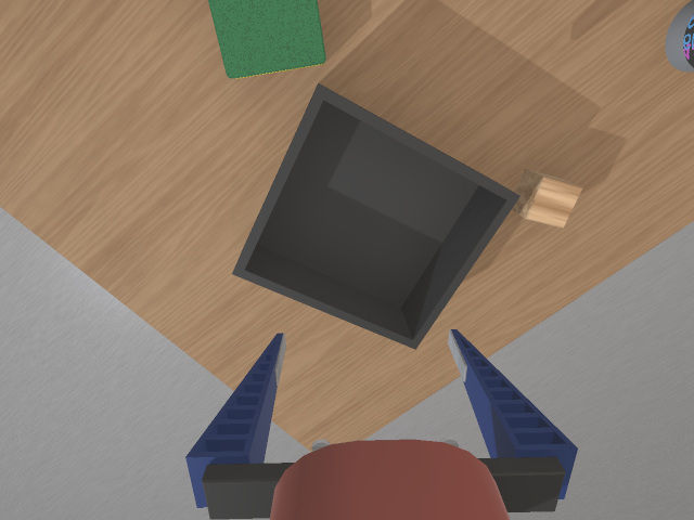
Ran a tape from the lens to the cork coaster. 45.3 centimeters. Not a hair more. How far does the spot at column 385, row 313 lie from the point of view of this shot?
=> 31.2 centimeters
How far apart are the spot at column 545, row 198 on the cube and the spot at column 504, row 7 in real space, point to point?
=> 12.3 centimeters
